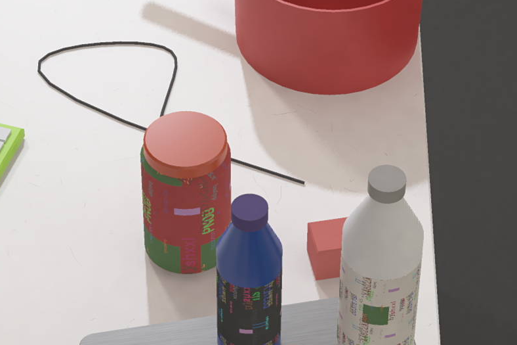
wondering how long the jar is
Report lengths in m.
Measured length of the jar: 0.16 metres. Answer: 0.16 metres
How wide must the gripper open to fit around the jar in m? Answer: About 0.08 metres
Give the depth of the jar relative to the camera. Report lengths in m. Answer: About 1.8 metres
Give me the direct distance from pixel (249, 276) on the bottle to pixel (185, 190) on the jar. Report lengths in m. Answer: About 0.2 metres
